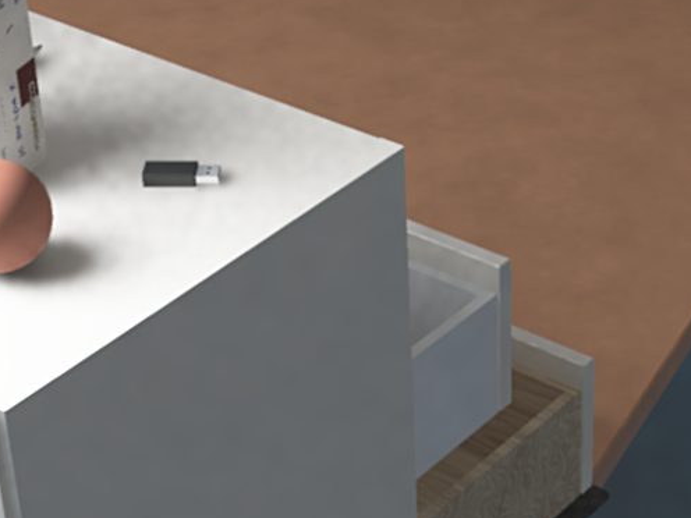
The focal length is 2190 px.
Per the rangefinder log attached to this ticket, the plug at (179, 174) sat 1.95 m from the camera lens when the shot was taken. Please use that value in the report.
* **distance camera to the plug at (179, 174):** 1.95 m
